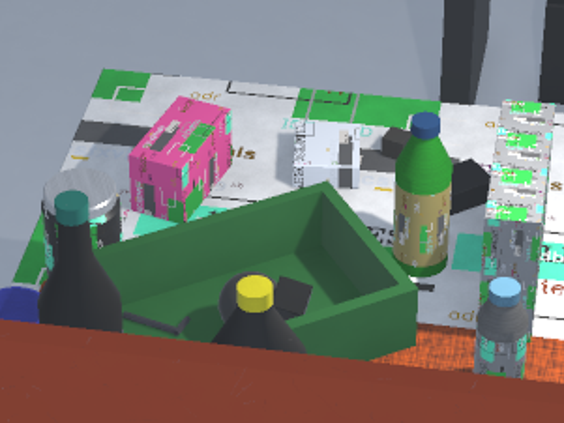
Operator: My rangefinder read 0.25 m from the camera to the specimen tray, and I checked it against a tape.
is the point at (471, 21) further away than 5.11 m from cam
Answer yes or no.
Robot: no
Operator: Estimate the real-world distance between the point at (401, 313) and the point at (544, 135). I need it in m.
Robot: roughly 0.24 m
